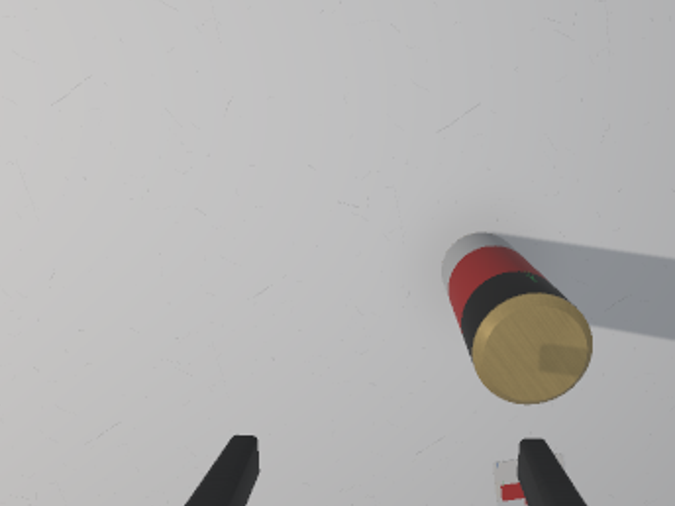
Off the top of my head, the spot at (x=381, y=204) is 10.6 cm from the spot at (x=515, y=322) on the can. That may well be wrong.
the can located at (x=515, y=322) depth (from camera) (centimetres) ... 20
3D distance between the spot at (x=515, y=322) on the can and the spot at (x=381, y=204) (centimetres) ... 14.9
